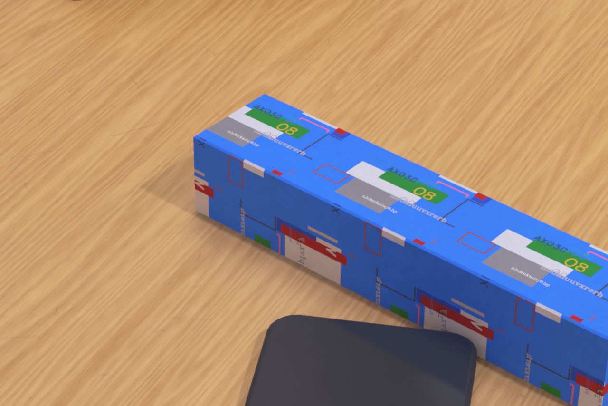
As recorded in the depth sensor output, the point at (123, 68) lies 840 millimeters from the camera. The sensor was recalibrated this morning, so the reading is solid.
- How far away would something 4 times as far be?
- 3360 millimeters
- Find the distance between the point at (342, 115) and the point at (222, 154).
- 100 millimeters
